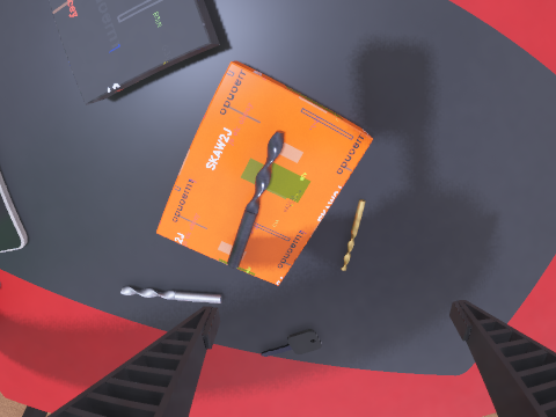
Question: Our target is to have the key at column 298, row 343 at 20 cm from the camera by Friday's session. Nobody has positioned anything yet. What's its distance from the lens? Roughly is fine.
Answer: 26 cm

